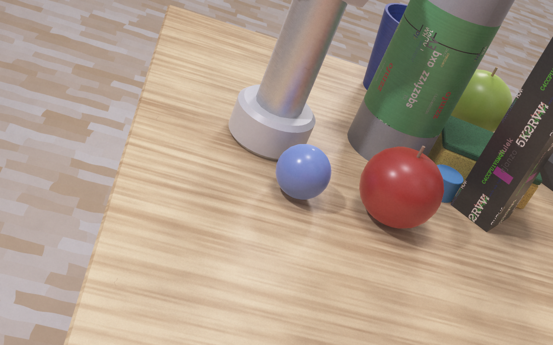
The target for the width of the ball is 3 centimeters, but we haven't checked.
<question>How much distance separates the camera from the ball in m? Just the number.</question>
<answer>0.53</answer>
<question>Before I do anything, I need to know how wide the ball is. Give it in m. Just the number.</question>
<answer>0.042</answer>
